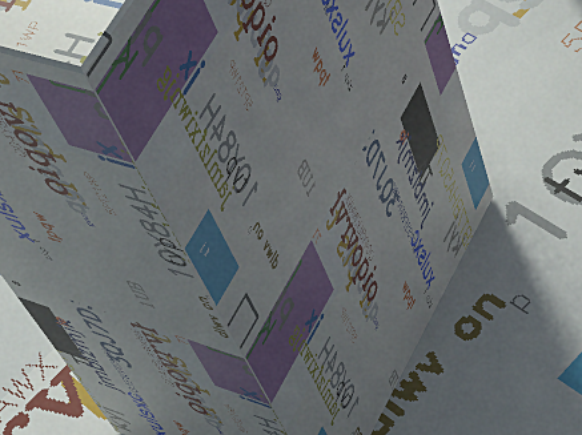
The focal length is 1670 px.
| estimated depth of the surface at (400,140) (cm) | 38 |
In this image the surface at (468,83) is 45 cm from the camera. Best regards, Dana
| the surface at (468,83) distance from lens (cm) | 45 |
